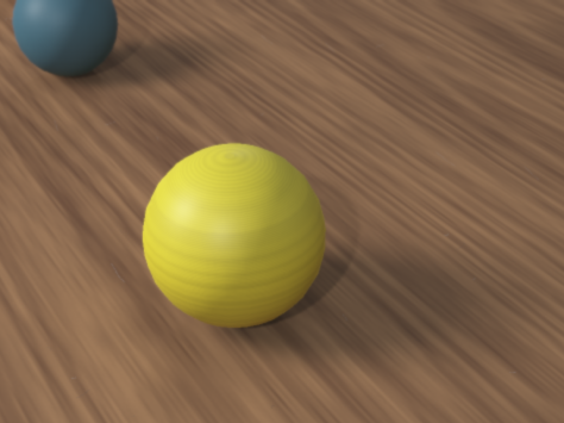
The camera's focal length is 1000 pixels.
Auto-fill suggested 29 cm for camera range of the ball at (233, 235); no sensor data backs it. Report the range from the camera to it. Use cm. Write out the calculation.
Actual span ≈ 6.3 cm
Endpoints: (170, 300), (298, 171)
Span in pixels = sqrt((298 - 170)^2 + (300 - 171)^2) = 182 px
Depth = focal length * actual span / span in pixels = 1000 * 6.3 / 182 = 34.6 cm
